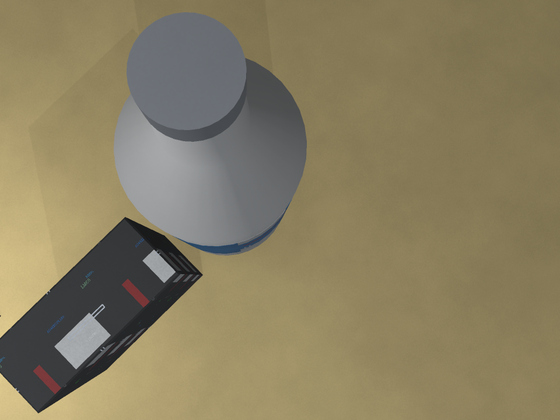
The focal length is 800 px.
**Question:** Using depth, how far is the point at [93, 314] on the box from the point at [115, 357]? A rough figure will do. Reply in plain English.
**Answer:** The distance from the point at [93, 314] on the box to the point at [115, 357] is 13 cm.

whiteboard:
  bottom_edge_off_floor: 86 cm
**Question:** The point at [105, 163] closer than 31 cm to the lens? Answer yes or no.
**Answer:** No.

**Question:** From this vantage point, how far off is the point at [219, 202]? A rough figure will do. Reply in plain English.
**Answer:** Measured from the camera, the point at [219, 202] is 28 cm away.

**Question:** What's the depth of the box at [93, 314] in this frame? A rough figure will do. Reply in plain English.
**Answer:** The box at [93, 314] sits 33 cm from the camera.

